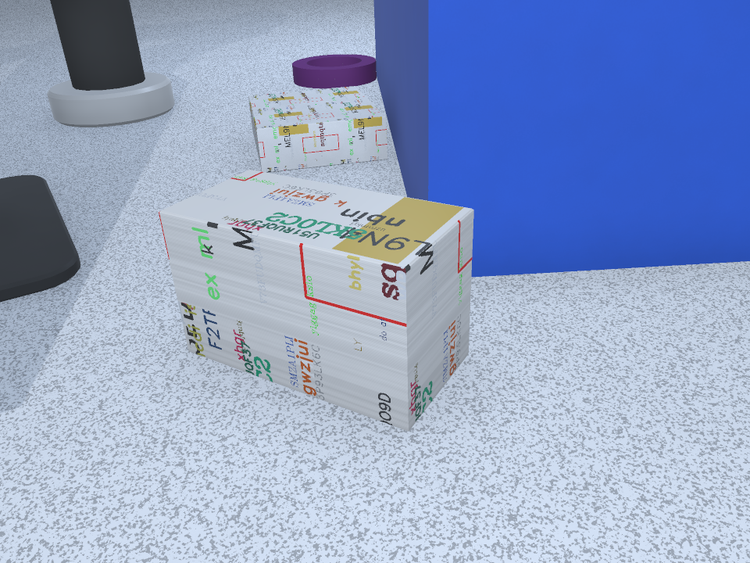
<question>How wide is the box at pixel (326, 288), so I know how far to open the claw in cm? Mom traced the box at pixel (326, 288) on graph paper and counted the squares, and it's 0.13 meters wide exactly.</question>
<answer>13</answer>
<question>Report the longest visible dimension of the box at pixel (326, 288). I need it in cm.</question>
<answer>18.9</answer>
